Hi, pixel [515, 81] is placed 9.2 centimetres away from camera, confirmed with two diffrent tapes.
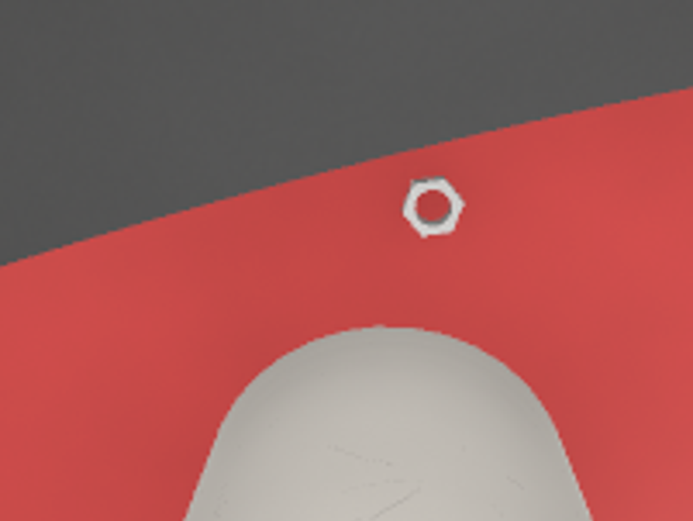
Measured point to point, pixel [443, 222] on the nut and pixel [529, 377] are 3.6 centimetres apart.
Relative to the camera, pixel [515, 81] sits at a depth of 9.2 centimetres.
